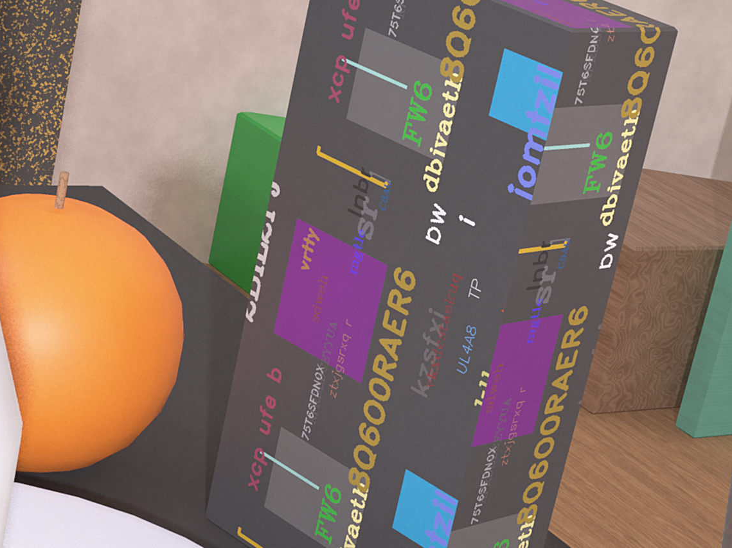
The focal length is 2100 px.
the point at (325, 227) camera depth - 53.8 centimetres
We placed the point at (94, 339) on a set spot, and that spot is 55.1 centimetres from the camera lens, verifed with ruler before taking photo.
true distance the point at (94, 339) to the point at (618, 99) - 15.3 centimetres
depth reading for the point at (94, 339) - 55.1 centimetres
